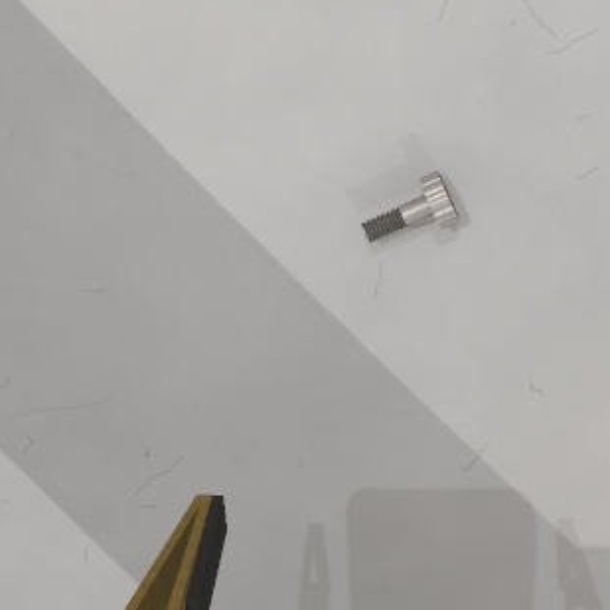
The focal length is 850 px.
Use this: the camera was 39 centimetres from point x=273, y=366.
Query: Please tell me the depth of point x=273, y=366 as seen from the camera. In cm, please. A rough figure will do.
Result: Seen from the camera, point x=273, y=366 lies at a depth of 39 centimetres.
